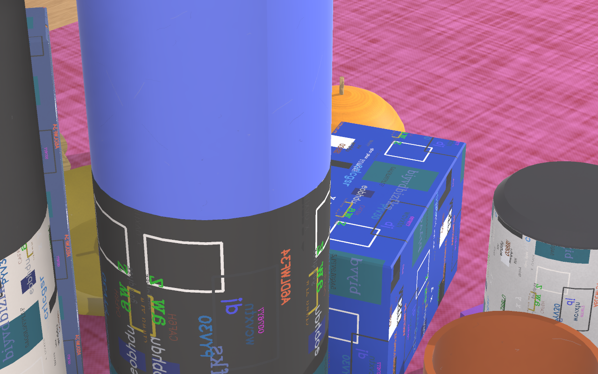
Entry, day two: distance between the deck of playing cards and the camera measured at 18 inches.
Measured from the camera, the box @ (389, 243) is 22 inches away.
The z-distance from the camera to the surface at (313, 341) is 19 inches.
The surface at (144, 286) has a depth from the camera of 18 inches.
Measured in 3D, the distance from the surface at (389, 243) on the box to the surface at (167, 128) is 7 inches.
